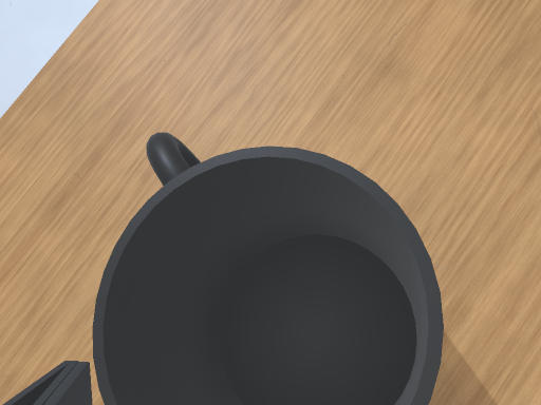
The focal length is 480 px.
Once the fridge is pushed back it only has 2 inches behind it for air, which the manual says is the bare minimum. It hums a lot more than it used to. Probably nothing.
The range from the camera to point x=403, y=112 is 8 inches.
